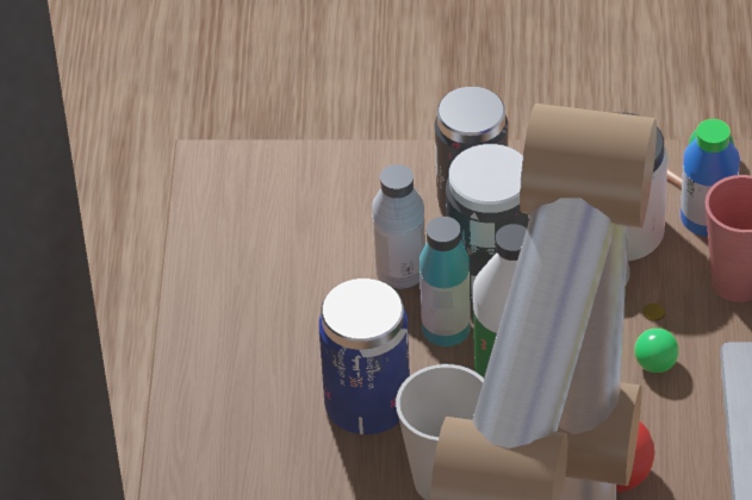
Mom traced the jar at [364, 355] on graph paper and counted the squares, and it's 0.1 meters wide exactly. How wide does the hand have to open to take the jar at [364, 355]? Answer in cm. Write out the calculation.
True span = 10.0 cm (your figure)
Answer: 10.0 cm
